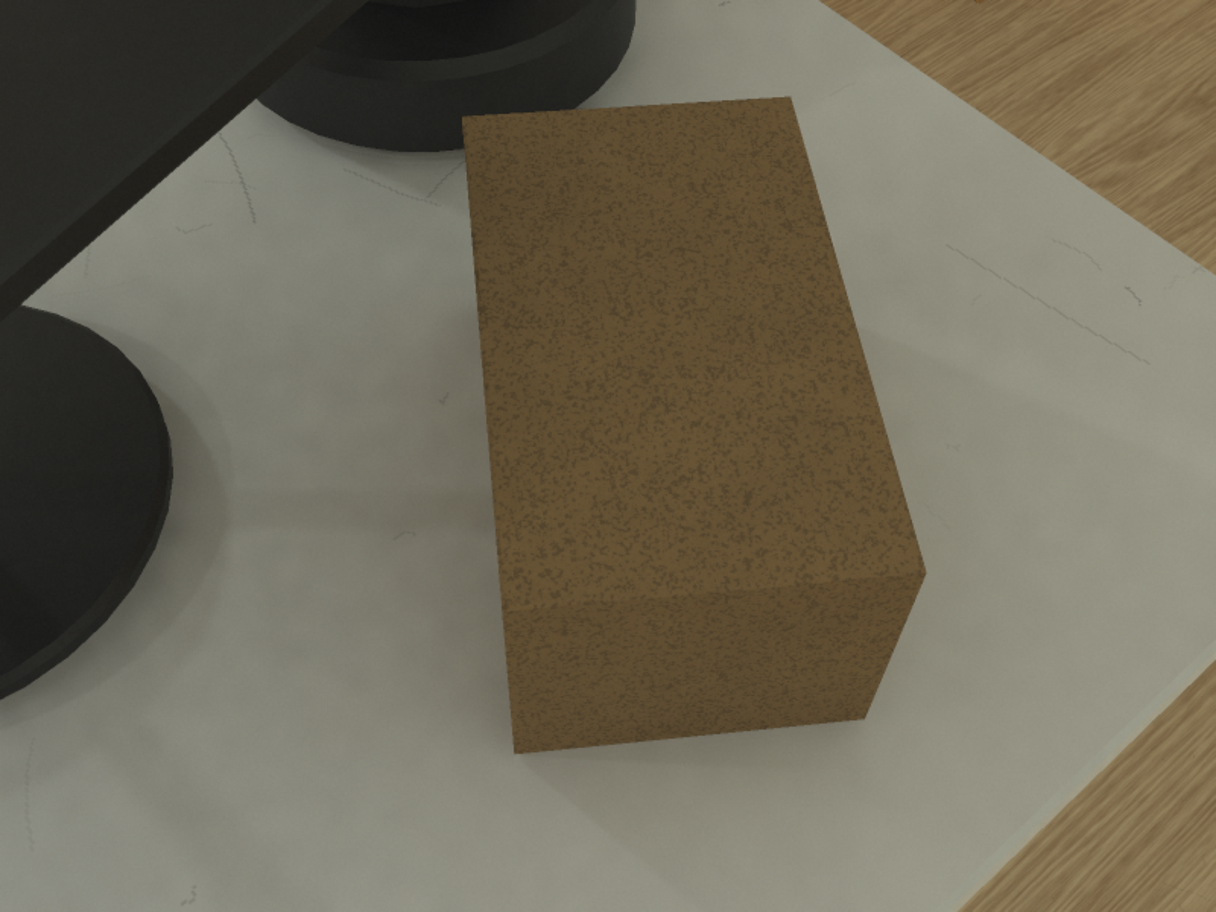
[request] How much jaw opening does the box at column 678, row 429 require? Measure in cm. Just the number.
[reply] 8.1
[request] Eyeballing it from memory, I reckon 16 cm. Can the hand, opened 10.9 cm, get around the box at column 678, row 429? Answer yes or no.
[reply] yes
